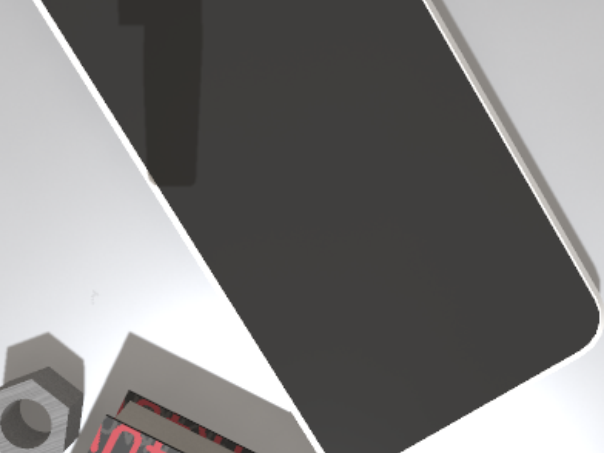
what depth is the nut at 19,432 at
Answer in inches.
Approx. 6.9 inches
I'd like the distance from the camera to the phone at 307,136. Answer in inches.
Approx. 6.3 inches
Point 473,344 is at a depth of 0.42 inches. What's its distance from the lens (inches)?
I think there's been a mix-up: it looks like 6.4 inches, not 0.42 inches.
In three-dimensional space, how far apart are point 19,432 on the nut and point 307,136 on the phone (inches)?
Approx. 4 inches
